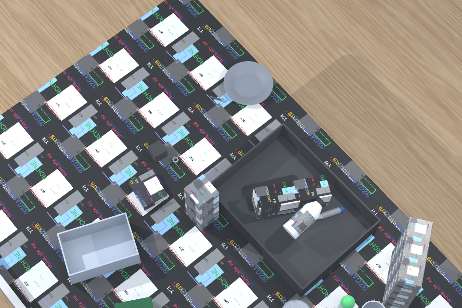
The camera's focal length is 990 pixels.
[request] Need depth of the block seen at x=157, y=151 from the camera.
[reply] 286 centimetres
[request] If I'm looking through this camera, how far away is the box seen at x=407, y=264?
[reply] 247 centimetres
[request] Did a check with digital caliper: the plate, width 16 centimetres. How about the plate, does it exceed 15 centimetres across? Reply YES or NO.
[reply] YES
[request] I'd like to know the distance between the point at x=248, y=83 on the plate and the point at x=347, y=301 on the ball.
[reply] 80 centimetres
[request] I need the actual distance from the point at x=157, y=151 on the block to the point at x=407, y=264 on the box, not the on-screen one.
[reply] 88 centimetres
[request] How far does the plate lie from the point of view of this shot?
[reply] 324 centimetres
